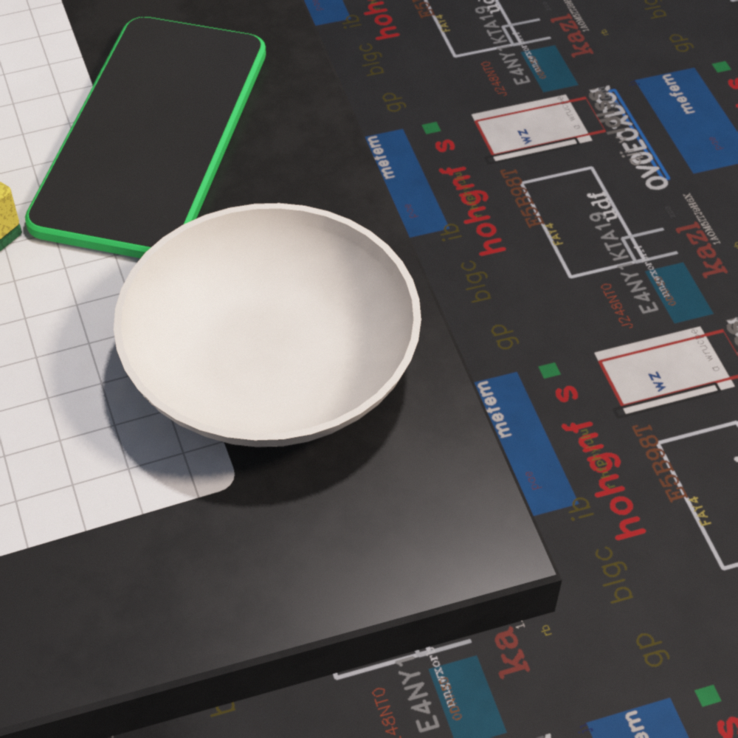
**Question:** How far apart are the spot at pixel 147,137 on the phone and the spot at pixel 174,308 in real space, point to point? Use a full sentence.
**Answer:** Going straight from the spot at pixel 147,137 on the phone to the spot at pixel 174,308 covers 11.2 cm.

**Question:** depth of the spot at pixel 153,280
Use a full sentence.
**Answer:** The depth at the spot at pixel 153,280 is 62.5 cm.

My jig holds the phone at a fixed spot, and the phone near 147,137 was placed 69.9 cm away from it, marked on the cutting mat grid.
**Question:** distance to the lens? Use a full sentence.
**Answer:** The range from the camera to the phone near 147,137 is 69.9 cm.

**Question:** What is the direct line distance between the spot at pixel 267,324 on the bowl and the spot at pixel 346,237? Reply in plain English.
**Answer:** Straight-line distance, the spot at pixel 267,324 on the bowl to the spot at pixel 346,237: 5.1 cm.

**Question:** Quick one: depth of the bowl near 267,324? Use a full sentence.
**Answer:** The bowl near 267,324 has a depth from the camera of 63.5 cm.

